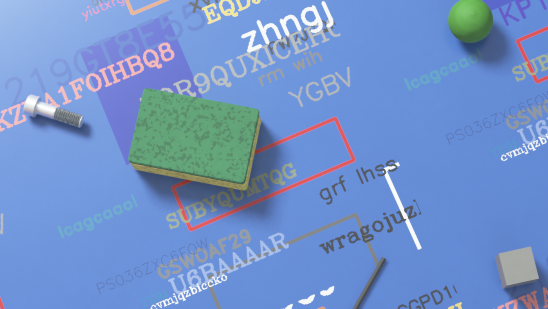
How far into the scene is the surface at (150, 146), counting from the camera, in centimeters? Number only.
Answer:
124
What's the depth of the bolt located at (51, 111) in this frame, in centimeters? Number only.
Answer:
127
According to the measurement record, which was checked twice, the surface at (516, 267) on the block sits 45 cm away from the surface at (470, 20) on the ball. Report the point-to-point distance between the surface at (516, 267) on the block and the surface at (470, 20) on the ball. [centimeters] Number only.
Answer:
45
